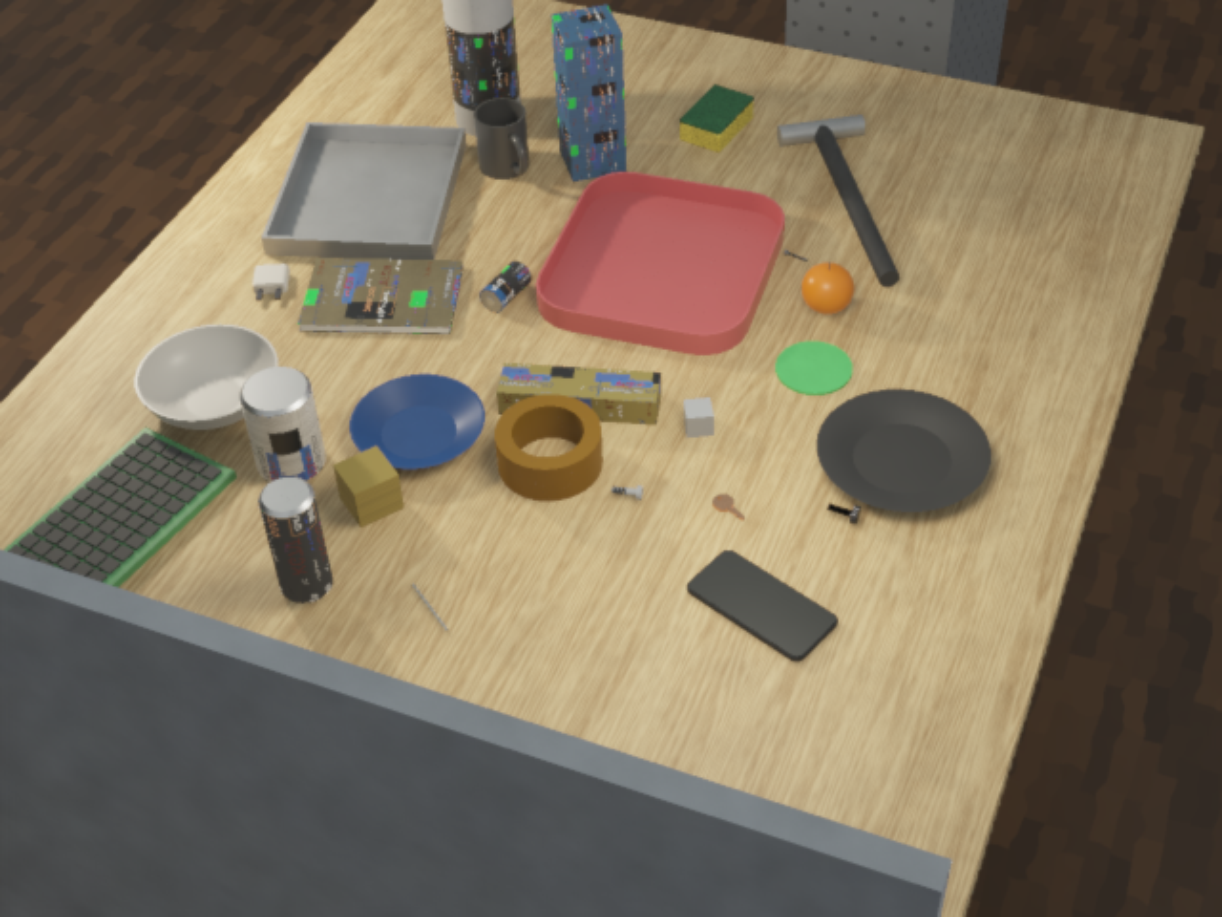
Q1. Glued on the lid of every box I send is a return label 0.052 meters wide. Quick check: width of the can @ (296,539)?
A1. ~0.05 meters

